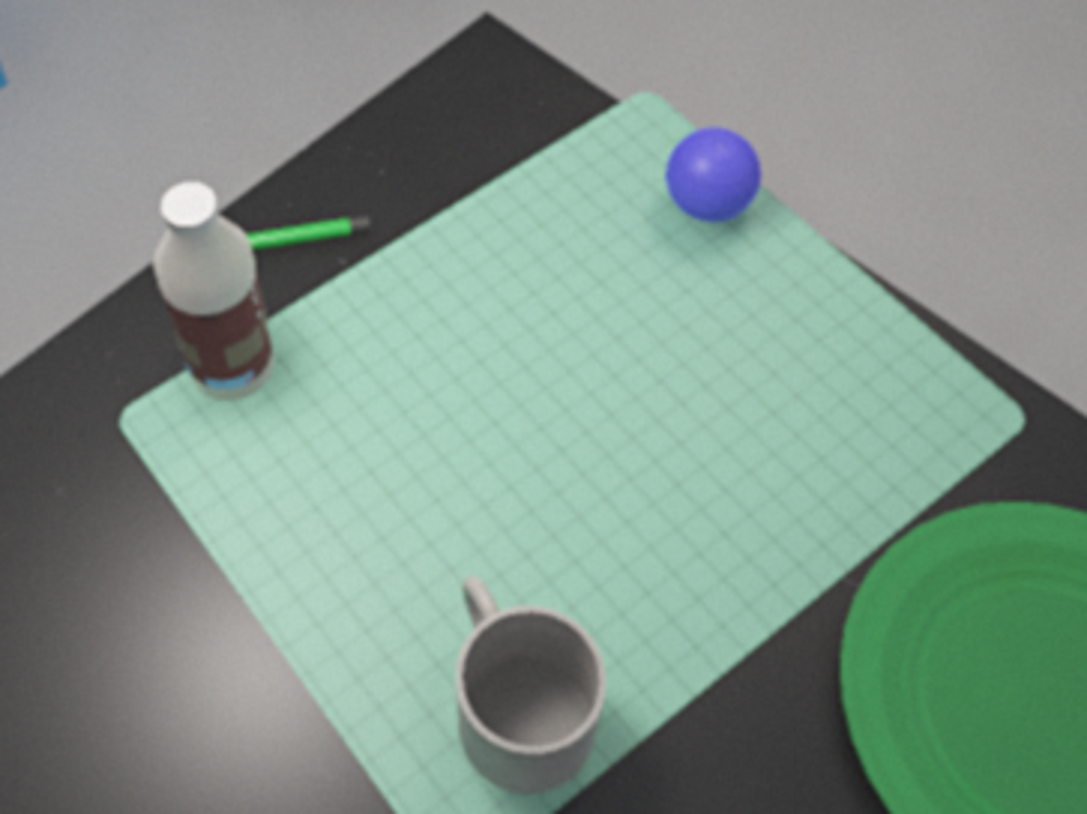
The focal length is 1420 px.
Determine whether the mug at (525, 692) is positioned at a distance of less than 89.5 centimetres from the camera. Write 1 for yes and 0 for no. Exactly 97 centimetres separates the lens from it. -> 0
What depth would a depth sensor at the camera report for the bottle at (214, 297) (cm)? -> 99.9 centimetres.
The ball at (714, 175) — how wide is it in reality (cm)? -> 7.4 centimetres.
